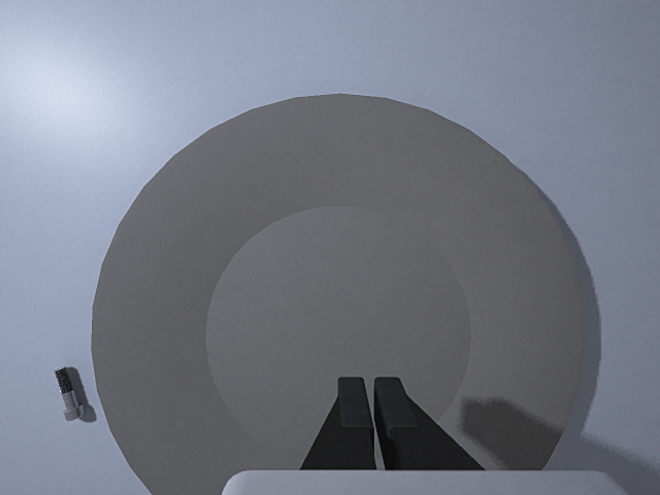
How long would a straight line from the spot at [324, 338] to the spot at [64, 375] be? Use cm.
About 14.5 cm.

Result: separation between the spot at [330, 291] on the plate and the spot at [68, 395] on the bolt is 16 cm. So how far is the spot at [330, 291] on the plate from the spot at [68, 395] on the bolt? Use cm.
16 cm.

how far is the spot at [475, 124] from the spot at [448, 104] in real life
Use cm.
About 1.9 cm.

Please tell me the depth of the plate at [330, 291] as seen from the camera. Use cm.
About 21.2 cm.

